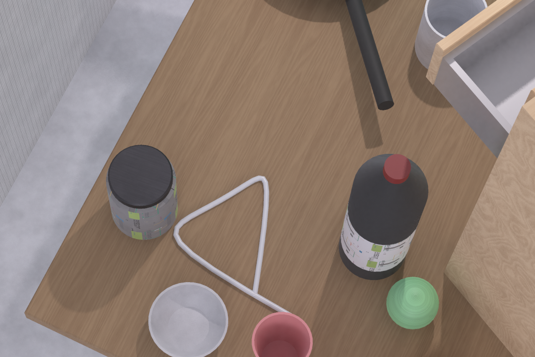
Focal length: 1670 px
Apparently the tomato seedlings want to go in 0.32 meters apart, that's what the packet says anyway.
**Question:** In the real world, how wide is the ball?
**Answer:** Around 0.06 meters.

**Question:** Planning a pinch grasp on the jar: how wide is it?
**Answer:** Around 0.08 meters.

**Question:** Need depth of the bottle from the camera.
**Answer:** Around 1.91 meters.

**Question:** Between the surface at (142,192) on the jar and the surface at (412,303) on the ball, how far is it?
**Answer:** Around 0.36 meters.

